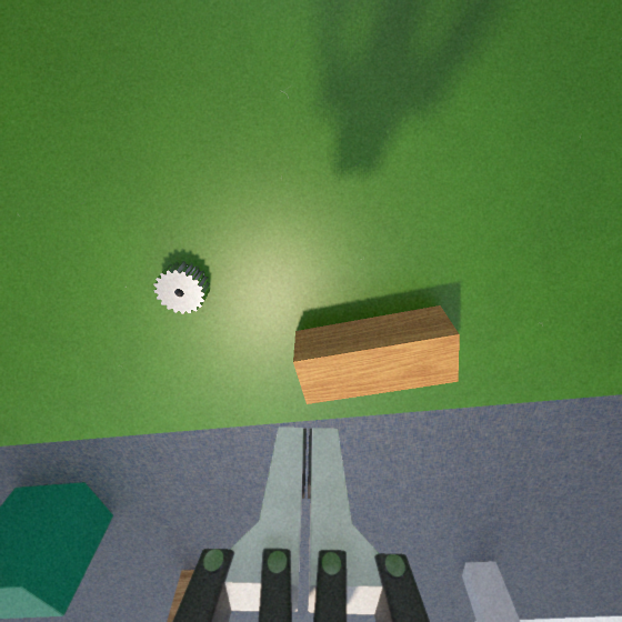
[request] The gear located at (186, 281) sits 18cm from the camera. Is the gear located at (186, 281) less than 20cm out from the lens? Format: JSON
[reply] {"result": true}
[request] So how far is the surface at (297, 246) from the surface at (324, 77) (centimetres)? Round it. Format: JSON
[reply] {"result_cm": 8}
